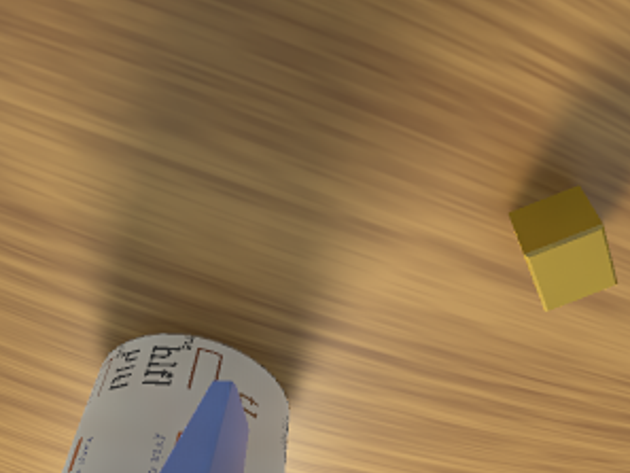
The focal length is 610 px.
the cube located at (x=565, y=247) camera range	15.3 cm
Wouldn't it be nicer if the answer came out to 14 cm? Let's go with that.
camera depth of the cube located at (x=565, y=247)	15.3 cm
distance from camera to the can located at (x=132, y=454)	16 cm
